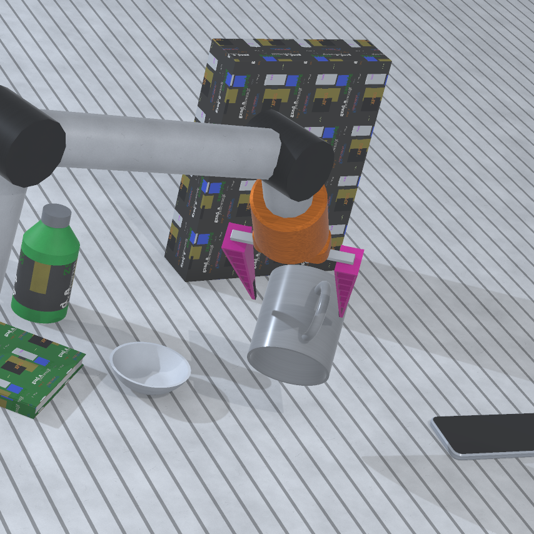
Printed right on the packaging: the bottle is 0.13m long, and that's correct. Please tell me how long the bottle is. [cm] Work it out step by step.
True size ≈ 13.0 cm, as given
Answer: 13.0 cm
